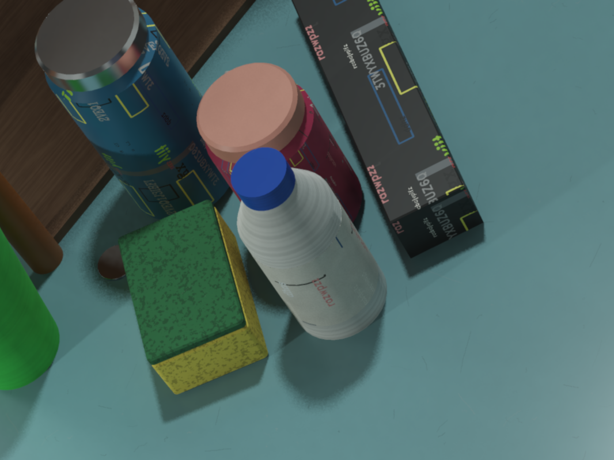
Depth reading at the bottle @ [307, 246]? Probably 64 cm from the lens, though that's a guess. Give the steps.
Actual span ≈ 5.2 cm
Edge pixels: (262, 269), (346, 213)
Span in pixels = √((346 − 262)² + (269 − 213)²) = 101 px
Focal length ≈ 2540 px
Distance from the camera = focal length × actual span / span in pixels = 2540 × 5.2 / 101 = 130.8 cm
